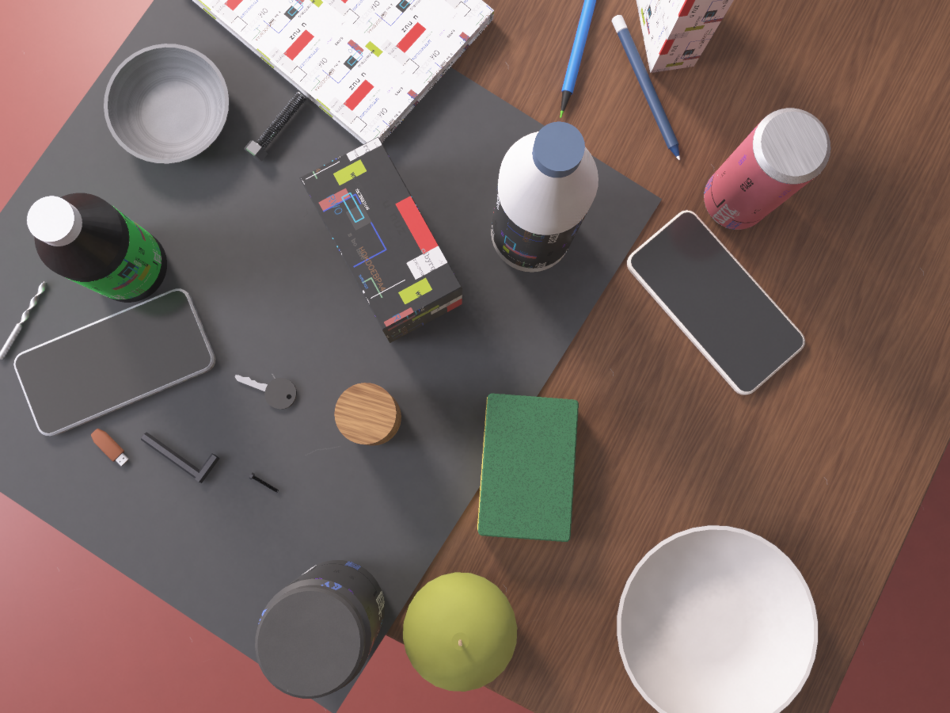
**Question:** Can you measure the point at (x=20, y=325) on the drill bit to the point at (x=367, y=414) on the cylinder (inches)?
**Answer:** 11.6 inches

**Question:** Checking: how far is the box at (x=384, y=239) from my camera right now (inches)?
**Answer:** 26.3 inches

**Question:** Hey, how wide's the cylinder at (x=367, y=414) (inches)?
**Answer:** 1.9 inches

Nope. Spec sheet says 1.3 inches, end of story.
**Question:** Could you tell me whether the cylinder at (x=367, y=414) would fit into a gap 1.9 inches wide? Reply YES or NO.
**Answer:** YES

